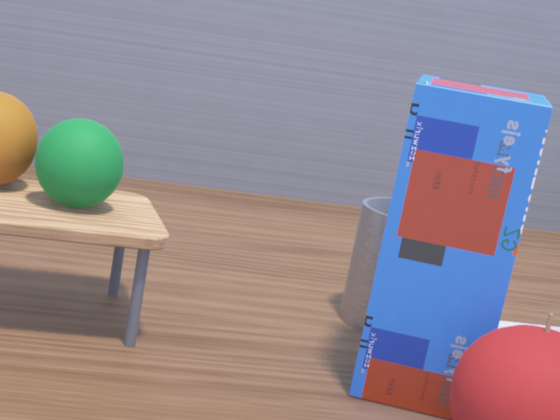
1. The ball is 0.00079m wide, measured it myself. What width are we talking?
About 0.055m, going by the photo. Is 0.00079m a typo?
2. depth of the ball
I'd estimate 0.679m.
